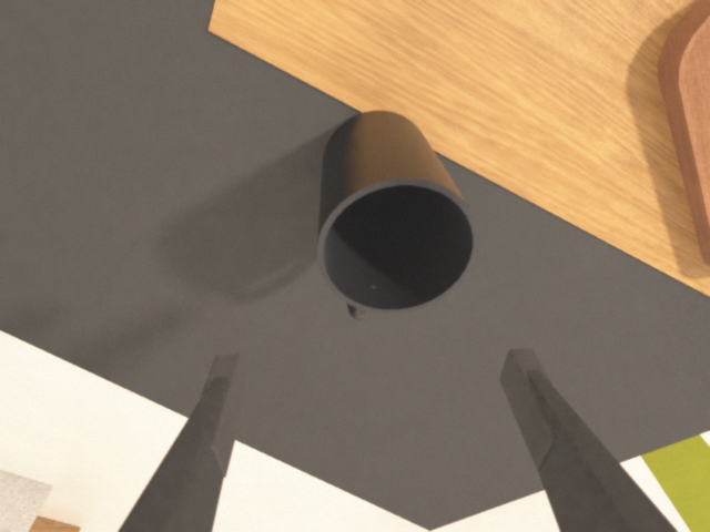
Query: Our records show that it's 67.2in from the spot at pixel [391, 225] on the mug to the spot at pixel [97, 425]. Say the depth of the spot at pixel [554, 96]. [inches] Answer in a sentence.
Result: Seen from the camera, the spot at pixel [554, 96] lies at a depth of 8.9in.
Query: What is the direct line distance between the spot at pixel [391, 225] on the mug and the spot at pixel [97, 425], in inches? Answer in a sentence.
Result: As the crow flies, the spot at pixel [391, 225] on the mug to the spot at pixel [97, 425] is 67.2in.
